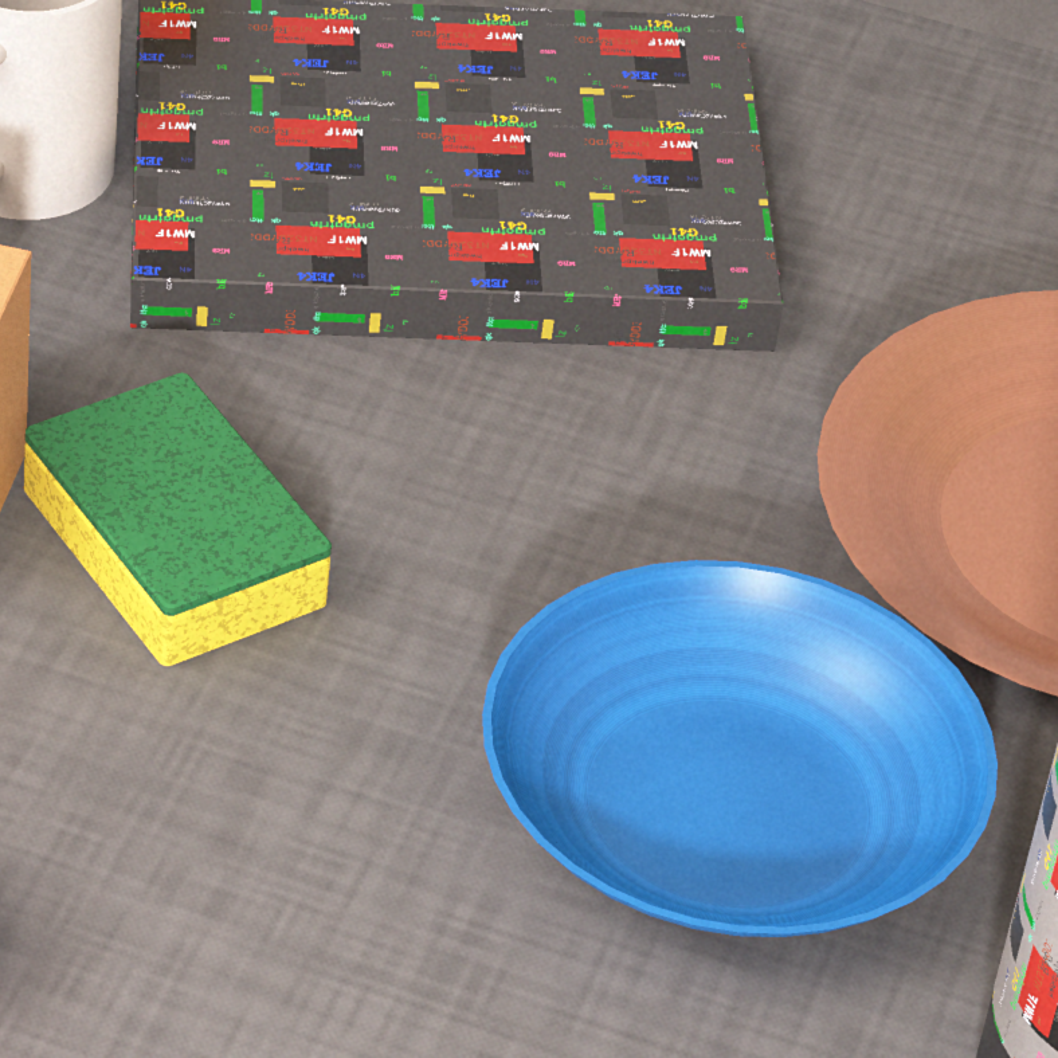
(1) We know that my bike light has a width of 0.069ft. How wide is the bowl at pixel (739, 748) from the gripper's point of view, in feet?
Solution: around 0.6ft
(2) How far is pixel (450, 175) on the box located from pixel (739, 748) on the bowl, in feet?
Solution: around 1ft
